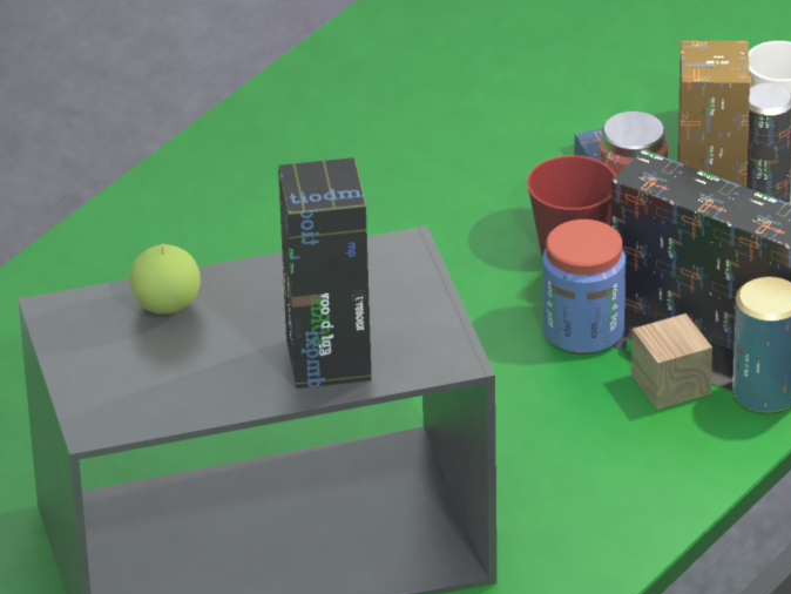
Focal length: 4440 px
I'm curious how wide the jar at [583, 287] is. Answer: Approximately 0.08 metres.
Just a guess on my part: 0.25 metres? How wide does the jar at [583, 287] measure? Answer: 0.08 metres or so.
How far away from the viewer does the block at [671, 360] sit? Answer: Maybe 4.29 metres.
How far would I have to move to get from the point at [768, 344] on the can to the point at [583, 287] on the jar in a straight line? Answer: Somewhere around 0.2 metres.
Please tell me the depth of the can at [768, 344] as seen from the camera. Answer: The can at [768, 344] sits about 4.26 metres away.
